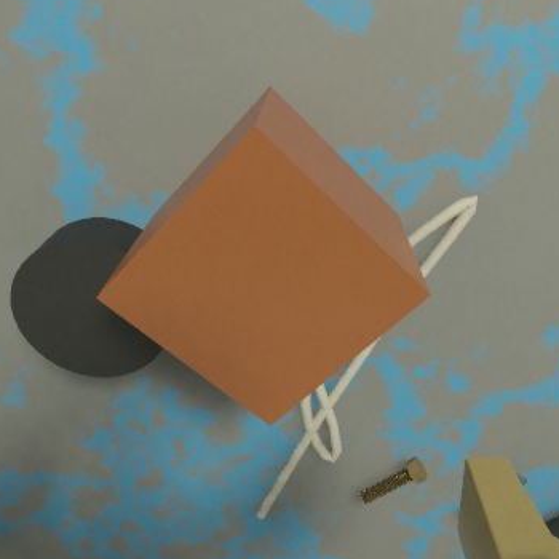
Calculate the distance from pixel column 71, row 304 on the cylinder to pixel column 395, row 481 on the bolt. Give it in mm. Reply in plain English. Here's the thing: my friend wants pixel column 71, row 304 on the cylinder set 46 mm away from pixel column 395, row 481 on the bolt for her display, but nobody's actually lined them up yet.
About 147 mm, straight-line.
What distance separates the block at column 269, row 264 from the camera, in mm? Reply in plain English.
Close to 135 mm.
